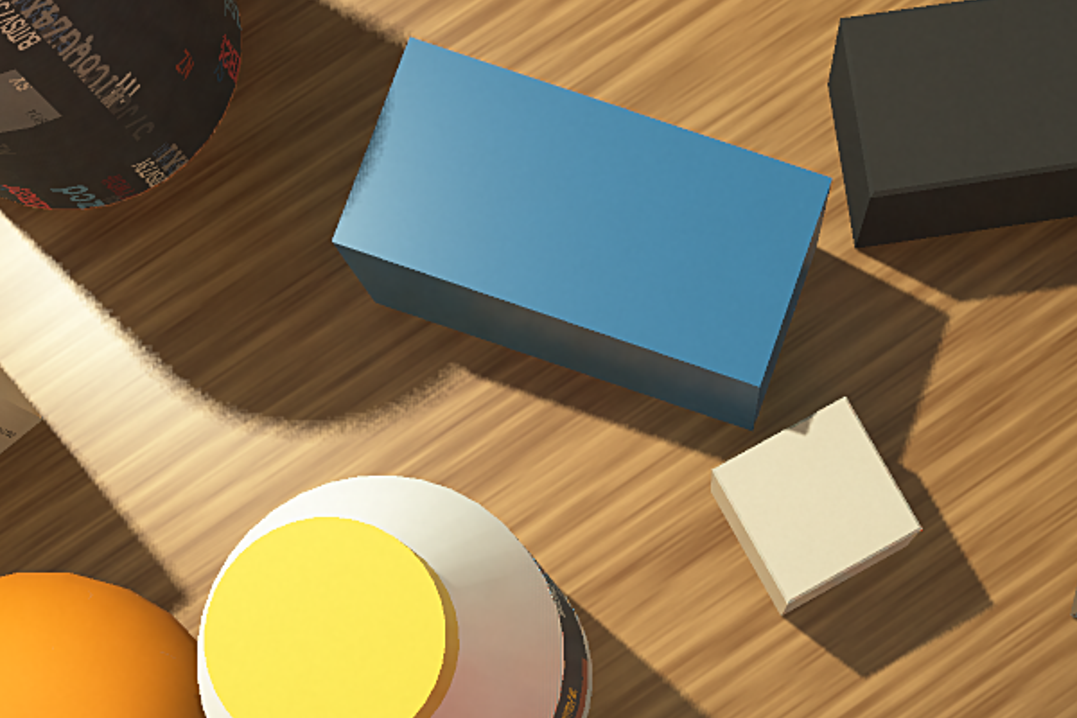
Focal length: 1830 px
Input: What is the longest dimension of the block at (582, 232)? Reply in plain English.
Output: The span of the block at (582, 232) along its longest direction is 7.9 centimeters.
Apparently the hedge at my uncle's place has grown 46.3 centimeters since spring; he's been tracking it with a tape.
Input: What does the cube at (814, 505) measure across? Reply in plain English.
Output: The width of the cube at (814, 505) is 3 centimeters.
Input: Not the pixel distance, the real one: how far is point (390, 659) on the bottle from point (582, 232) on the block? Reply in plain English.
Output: Point (390, 659) on the bottle and point (582, 232) on the block are 11.3 centimeters apart.
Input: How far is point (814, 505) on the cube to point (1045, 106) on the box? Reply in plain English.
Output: Point (814, 505) on the cube and point (1045, 106) on the box are 8.3 centimeters apart.
